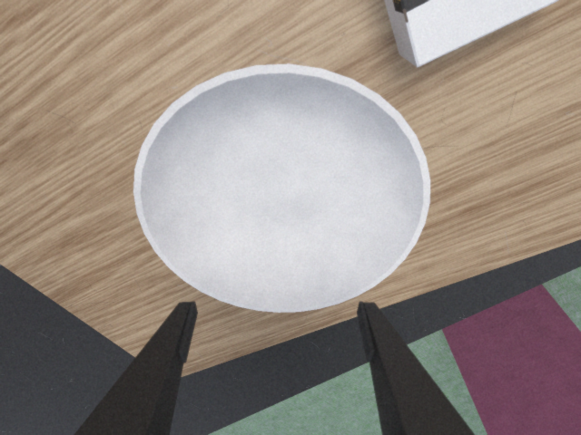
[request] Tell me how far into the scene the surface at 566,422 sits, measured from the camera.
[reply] 1078 millimeters
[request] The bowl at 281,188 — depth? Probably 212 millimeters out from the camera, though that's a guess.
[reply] 196 millimeters
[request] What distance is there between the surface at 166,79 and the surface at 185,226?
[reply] 76 millimeters
